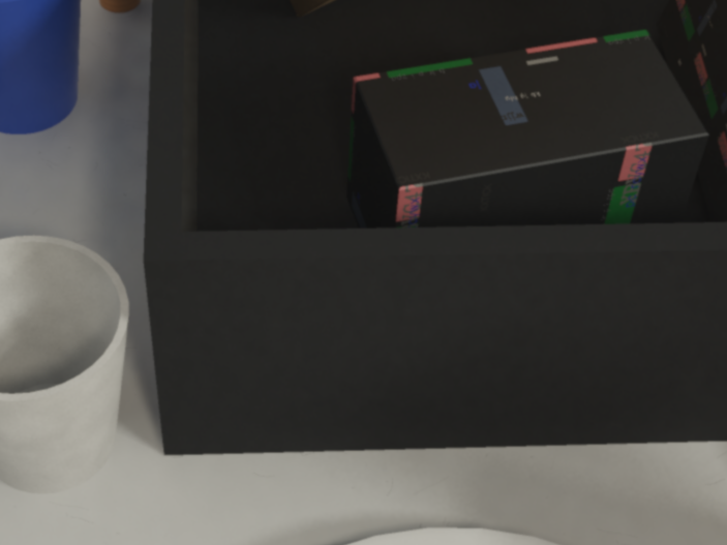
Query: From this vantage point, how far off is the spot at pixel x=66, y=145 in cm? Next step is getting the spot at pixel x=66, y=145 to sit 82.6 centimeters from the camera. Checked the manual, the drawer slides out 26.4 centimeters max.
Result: approximately 69.7 centimeters
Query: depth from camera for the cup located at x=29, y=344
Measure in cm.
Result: approximately 58.7 centimeters
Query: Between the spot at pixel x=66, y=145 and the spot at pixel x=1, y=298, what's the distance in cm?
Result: approximately 14.8 centimeters
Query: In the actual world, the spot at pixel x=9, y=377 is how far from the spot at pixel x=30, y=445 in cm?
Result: approximately 6.3 centimeters
